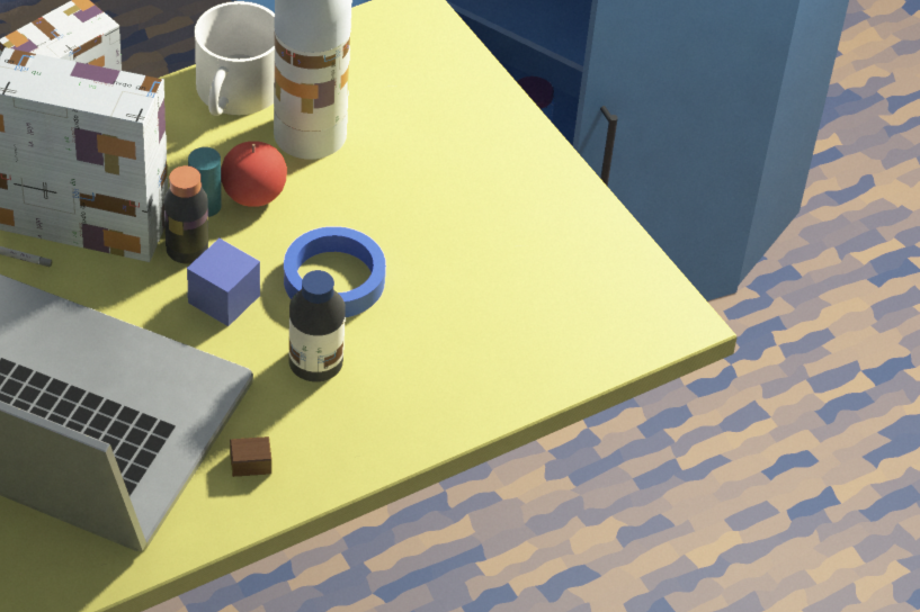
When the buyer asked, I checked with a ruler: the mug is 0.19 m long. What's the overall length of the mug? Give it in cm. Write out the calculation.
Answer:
Actual size ≈ 19.0 cm, as given
So the length is 19.0 cm.
